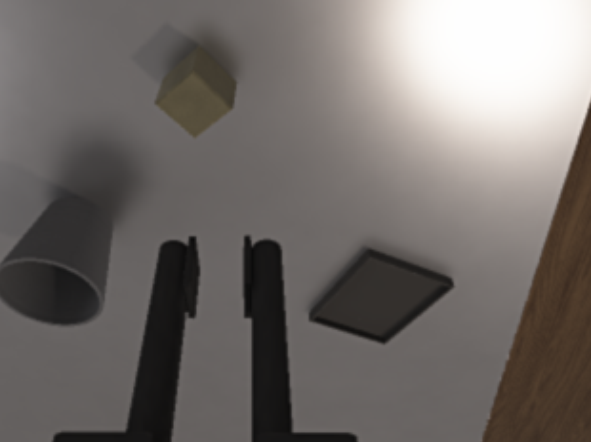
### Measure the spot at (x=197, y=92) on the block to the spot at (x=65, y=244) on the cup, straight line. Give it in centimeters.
15.2

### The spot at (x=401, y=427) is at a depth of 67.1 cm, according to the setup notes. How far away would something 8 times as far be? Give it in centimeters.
536.8

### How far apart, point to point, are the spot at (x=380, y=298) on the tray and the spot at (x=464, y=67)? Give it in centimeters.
23

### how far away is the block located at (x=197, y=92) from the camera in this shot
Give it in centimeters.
28.3

